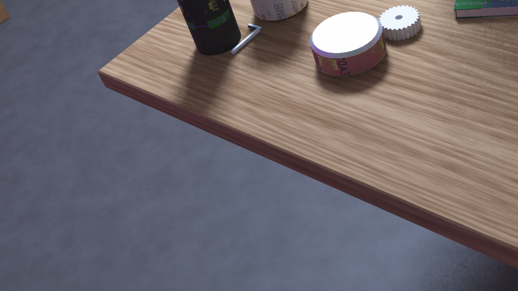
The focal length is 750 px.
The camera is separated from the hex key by 953 mm.
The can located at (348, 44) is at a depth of 844 mm.
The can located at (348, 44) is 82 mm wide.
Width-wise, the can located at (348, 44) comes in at 82 mm.
